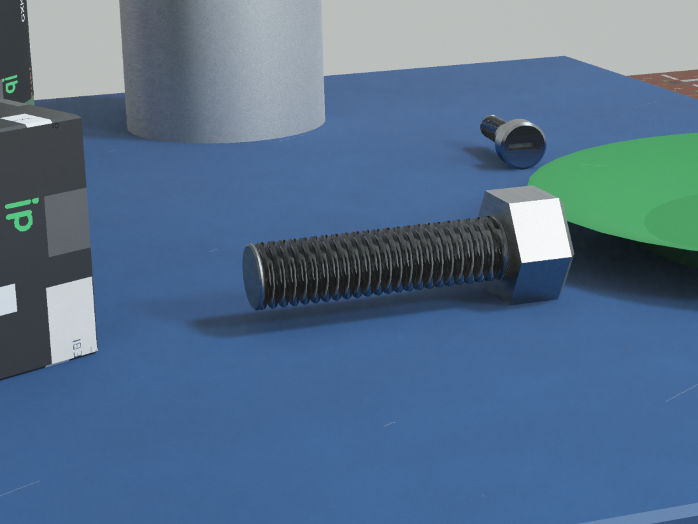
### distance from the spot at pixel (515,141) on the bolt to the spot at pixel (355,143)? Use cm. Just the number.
8.8

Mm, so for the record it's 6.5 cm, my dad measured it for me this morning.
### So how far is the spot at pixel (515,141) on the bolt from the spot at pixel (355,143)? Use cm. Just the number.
6.5

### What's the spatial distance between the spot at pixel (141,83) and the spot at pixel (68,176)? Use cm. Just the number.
22

